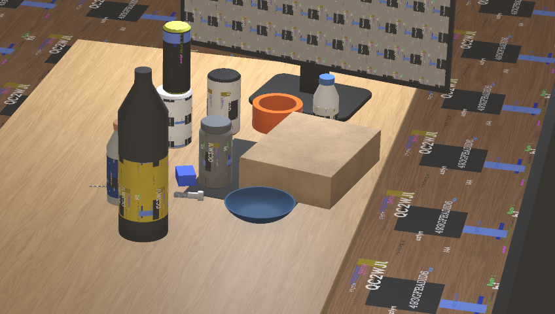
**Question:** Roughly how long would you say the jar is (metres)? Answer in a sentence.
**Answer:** It measures roughly 0.14 meters.

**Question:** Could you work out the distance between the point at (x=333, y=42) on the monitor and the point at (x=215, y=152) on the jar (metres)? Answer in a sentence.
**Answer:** They're about 0.48 meters apart.

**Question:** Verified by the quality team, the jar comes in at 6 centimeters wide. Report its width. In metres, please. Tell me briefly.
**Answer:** 0.06 meters wide.

